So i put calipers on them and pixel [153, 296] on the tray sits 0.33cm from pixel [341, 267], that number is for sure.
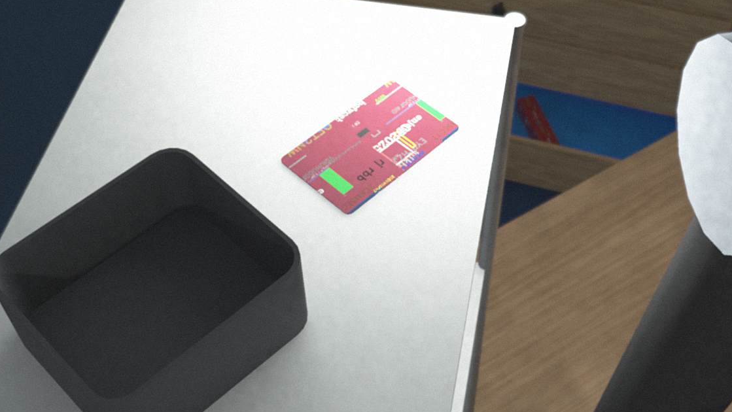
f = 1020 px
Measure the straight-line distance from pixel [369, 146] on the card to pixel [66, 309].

17.8cm

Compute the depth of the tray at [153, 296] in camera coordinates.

49.1cm

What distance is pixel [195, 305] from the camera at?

48.7cm

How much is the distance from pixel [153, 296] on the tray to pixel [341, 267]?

That 0.33cm doesn't fit this picture. I'd estimate 9.2cm.

